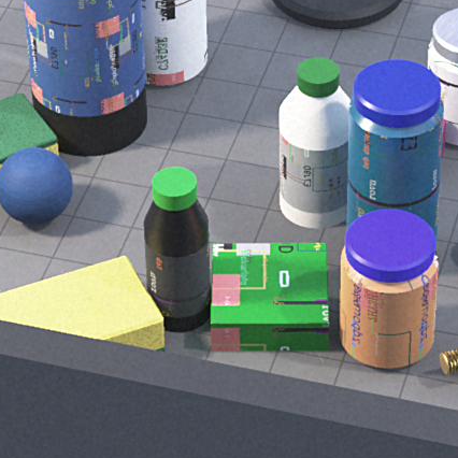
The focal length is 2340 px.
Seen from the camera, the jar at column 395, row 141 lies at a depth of 1.6 metres.
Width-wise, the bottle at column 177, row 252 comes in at 0.04 metres.
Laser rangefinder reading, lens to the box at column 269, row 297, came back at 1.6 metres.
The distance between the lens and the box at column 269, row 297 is 1.6 metres.
